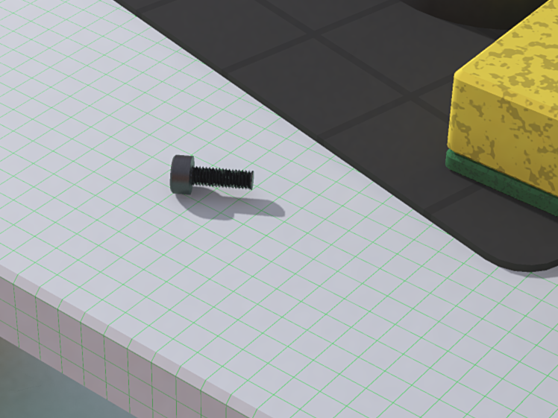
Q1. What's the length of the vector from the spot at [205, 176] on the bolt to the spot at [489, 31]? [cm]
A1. about 12.9 centimeters

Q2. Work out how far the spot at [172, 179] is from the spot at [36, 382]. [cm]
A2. about 89.6 centimeters

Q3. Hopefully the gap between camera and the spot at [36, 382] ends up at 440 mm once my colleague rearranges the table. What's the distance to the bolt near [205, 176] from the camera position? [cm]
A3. about 49.3 centimeters

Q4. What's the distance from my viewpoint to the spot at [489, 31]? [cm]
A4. about 56.9 centimeters

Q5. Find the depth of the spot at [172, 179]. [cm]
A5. about 49 centimeters

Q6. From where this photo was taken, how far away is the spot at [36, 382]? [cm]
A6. about 136 centimeters

